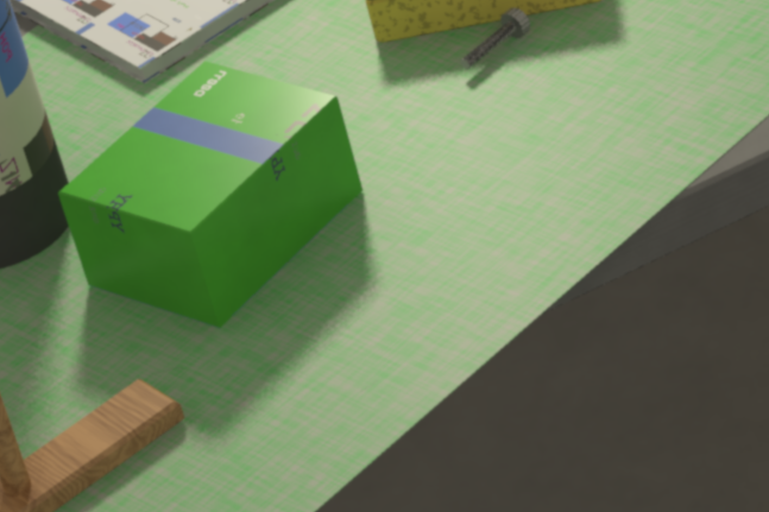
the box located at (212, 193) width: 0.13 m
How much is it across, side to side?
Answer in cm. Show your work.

Physical span ~ 13.0 cm (from the question)
Answer: 13.0 cm
